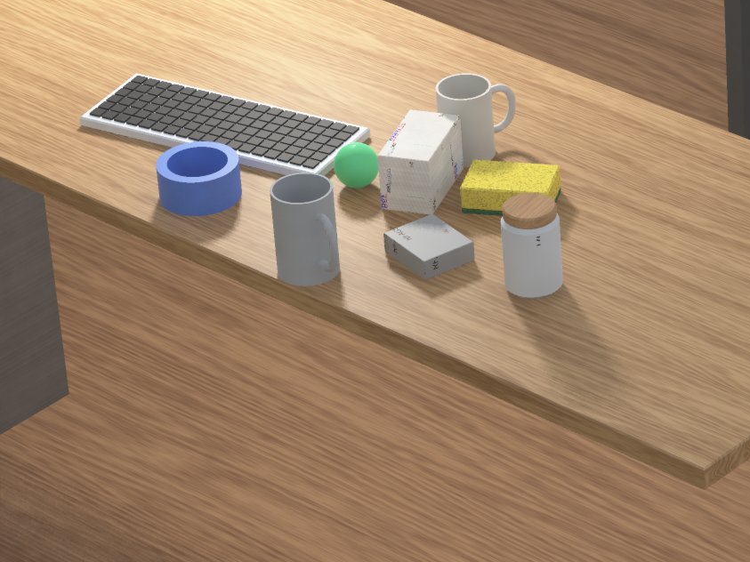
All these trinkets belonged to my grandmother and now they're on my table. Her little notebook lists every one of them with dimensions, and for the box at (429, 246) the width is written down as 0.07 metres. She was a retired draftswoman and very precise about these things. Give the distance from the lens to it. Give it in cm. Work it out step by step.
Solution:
True size ≈ 7.0 cm (from the question)
Opposite edges: (397, 259), (461, 234)
Size in pixels = √((461 - 397)² + (259 - 234)²) = 69 px
Focal length ≈ 4240 px
Depth = focal length · true size / size in pixels = 4240 · 7.0 / 69 = 430.1 cm
